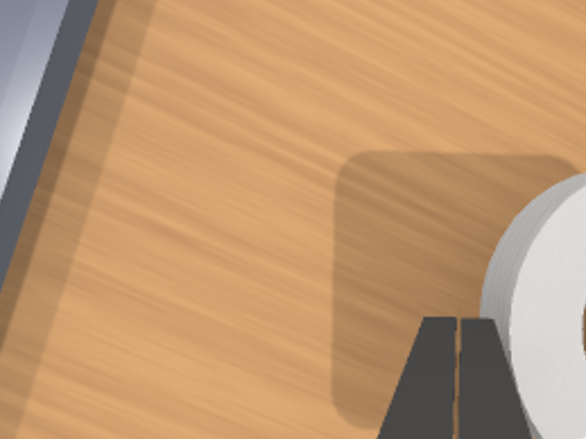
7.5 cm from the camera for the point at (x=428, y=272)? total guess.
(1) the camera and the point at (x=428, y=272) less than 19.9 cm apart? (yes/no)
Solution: Yes
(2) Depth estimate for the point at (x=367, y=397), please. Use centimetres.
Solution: 14.5 cm
